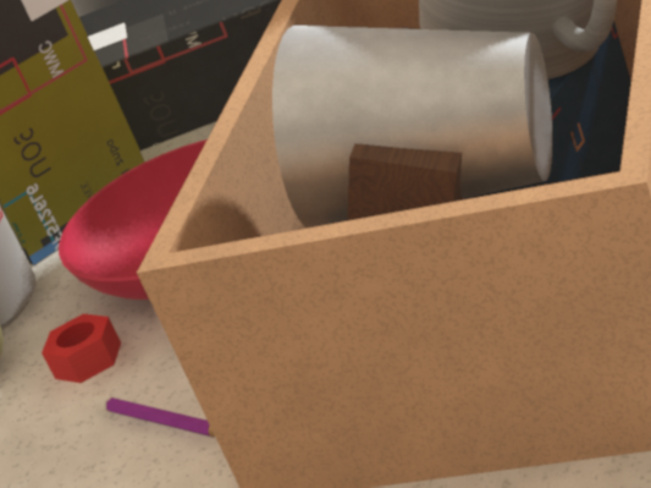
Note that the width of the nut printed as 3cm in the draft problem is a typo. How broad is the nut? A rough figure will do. roughly 4cm
